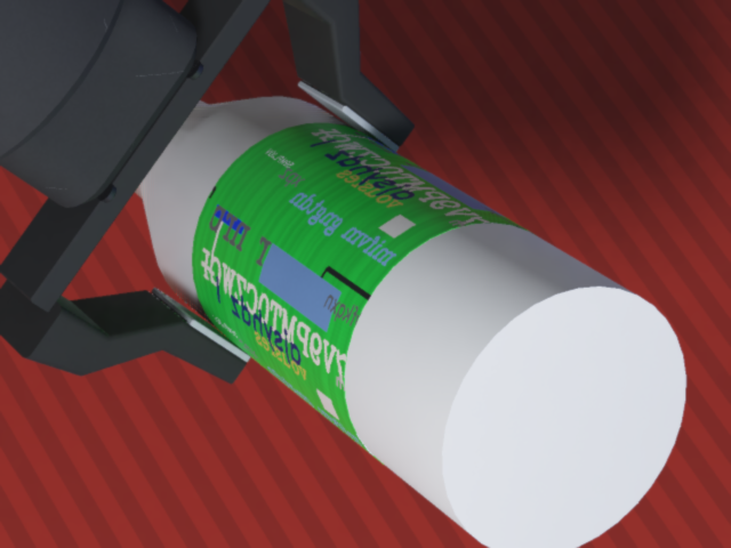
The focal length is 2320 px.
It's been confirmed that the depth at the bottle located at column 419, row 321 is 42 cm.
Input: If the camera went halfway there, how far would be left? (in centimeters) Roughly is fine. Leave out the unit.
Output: 21
